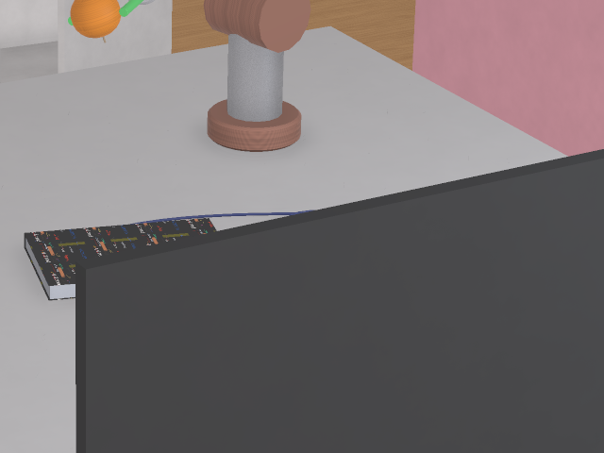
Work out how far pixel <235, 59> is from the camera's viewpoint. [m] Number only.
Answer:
3.68
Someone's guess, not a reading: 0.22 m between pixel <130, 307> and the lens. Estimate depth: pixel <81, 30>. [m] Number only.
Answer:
3.45
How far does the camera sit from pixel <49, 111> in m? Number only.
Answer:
3.81
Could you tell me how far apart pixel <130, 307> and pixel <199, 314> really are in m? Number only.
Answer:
0.07
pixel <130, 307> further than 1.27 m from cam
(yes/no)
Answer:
yes
